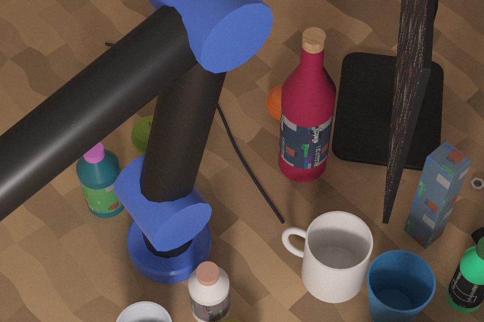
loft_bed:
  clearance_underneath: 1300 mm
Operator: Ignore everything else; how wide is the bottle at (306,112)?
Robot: Around 73 mm.
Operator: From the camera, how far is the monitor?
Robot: Around 1415 mm.
